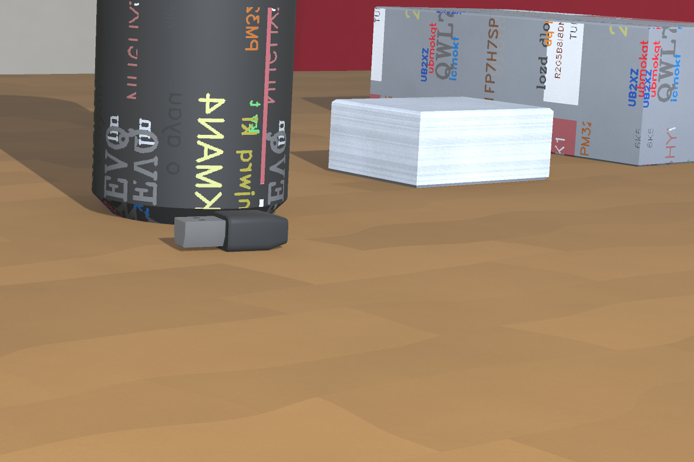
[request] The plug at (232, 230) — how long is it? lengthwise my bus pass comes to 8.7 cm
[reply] 3.2 cm
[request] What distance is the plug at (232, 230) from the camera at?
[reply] 45.7 cm
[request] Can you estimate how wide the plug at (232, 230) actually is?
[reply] 1.1 cm
